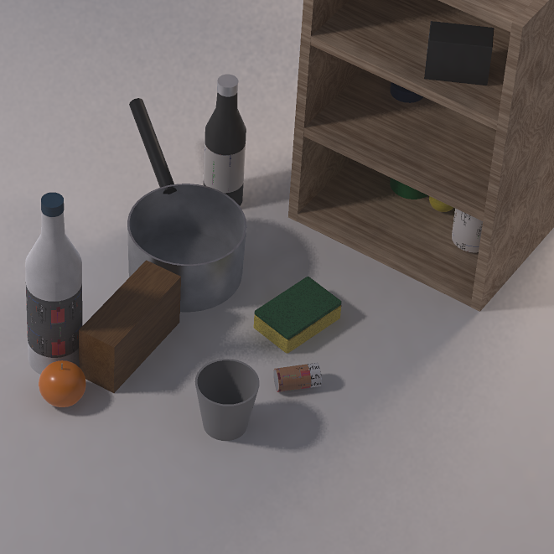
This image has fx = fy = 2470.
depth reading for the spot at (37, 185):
12 feet
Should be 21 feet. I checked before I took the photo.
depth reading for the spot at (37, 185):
21 feet
